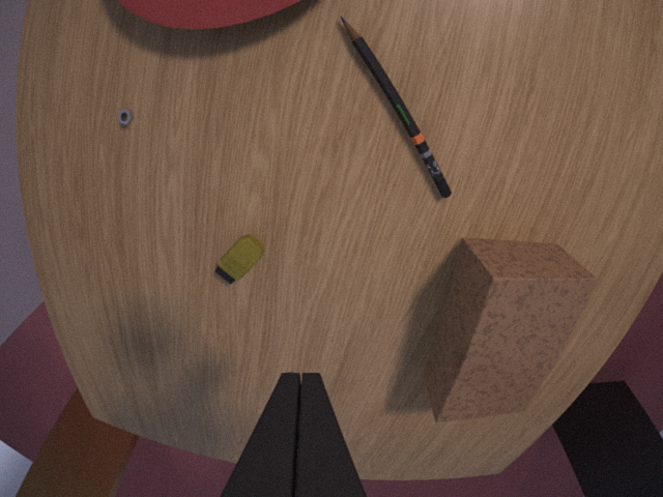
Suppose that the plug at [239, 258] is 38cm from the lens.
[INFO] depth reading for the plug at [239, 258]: 38cm
